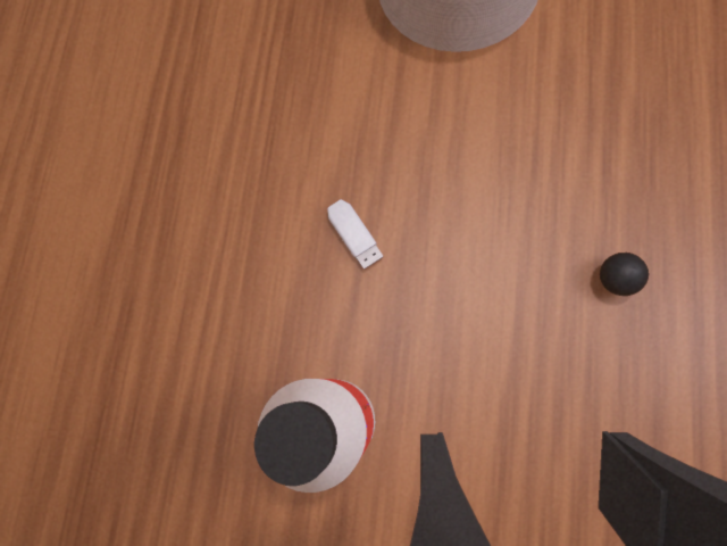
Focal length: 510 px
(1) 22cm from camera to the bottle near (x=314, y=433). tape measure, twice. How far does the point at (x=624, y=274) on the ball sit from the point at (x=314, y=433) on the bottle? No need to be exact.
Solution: 22cm.
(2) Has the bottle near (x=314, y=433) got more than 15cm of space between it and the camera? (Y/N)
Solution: Y.
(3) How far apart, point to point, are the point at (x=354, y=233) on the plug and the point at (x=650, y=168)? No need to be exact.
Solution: 22cm.
